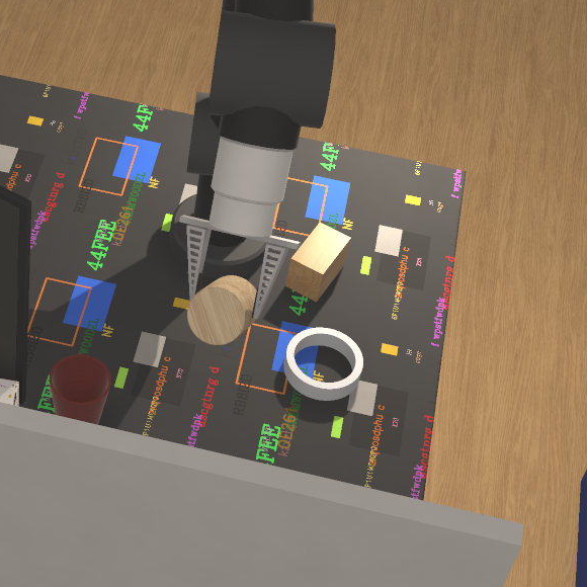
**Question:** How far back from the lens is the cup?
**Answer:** 1.93 metres

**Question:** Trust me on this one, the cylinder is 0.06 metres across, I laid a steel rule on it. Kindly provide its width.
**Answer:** 0.06 metres

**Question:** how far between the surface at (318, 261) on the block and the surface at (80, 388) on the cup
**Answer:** 0.38 metres

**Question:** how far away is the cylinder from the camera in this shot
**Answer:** 1.69 metres

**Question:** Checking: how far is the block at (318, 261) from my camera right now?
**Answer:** 2.21 metres

